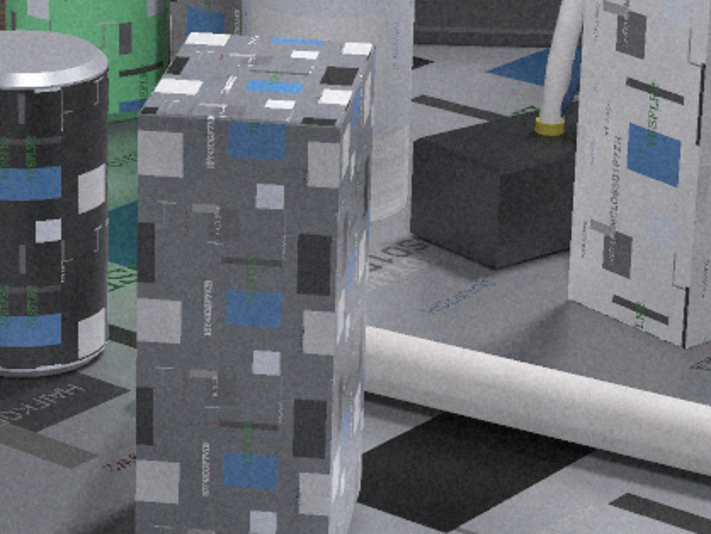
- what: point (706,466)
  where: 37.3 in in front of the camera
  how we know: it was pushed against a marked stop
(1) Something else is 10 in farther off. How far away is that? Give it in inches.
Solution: 47.3
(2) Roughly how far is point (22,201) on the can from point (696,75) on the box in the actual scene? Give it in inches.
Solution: 8.9
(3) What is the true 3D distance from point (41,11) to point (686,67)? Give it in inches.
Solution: 13
